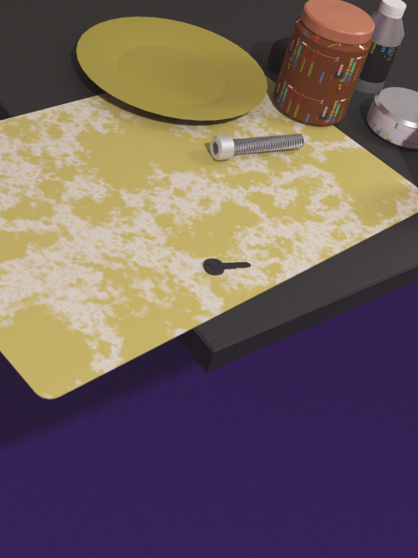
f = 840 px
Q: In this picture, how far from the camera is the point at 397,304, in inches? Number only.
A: 85.7
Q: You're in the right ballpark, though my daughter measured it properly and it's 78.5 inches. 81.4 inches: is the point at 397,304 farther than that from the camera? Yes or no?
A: no
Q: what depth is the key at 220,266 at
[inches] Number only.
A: 26.5
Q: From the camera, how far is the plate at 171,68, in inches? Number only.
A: 34.8
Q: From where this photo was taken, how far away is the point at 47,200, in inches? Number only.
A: 27.1
